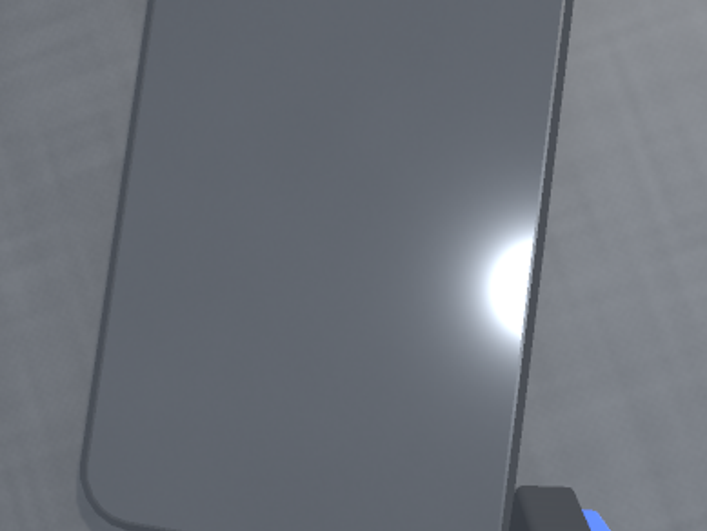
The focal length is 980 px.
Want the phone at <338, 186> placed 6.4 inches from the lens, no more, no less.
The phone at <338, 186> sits 6.3 inches from the camera.
